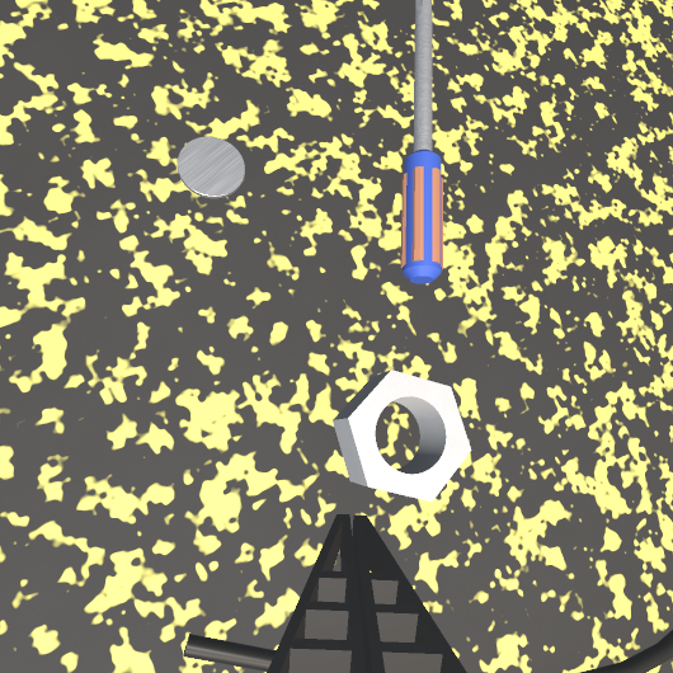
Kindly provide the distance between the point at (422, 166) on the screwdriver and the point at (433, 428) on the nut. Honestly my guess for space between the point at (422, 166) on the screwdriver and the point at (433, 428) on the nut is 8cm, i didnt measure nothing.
about 10cm
